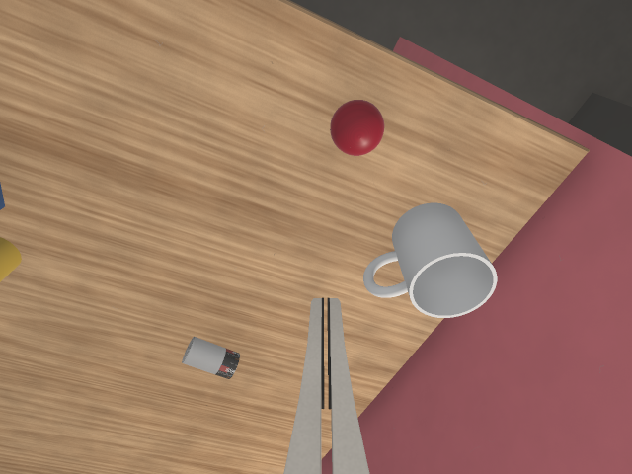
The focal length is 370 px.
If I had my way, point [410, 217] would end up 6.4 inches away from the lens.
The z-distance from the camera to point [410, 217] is 13.7 inches.
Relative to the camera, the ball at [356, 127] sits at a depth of 10.6 inches.
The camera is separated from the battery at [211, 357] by 17.2 inches.
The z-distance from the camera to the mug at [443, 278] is 14.2 inches.
